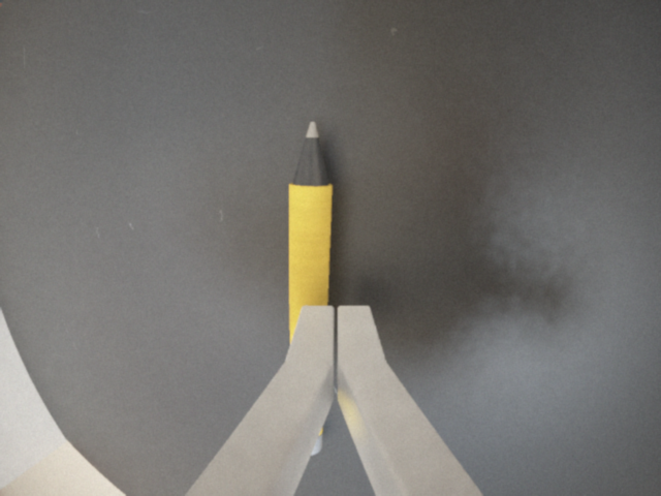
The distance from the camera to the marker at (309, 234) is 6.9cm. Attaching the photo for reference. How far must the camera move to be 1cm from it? 5.9cm
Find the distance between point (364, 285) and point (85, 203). 13.7cm
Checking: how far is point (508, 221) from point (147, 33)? 12.8cm
